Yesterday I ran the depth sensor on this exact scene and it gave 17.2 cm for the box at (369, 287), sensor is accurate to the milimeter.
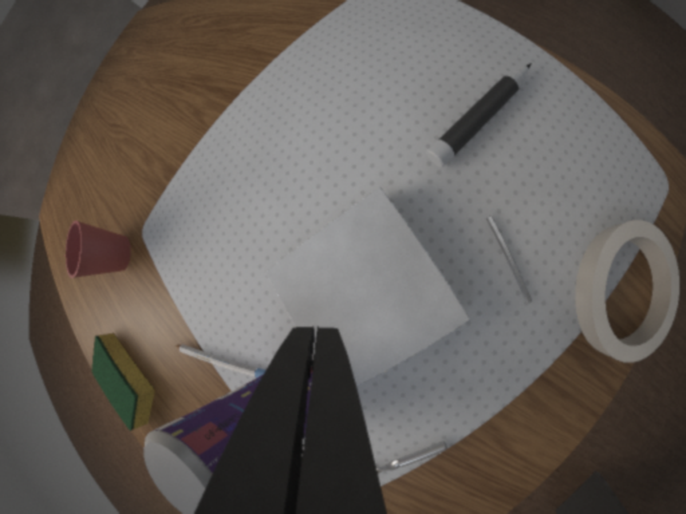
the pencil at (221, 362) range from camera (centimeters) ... 22.1
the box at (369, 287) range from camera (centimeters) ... 17.2
